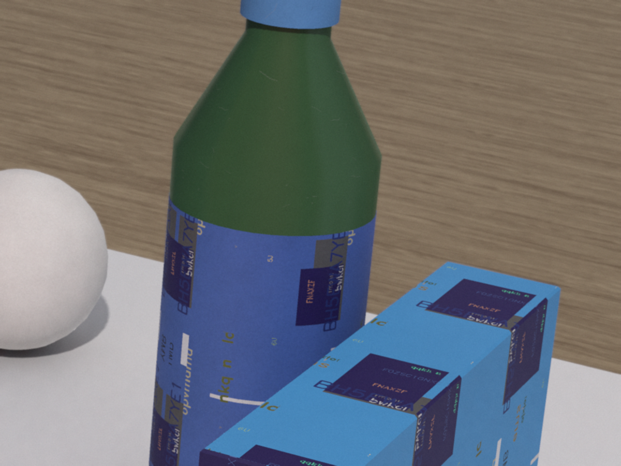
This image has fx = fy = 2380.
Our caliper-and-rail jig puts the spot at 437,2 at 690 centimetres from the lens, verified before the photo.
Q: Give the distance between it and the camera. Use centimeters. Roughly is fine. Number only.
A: 690
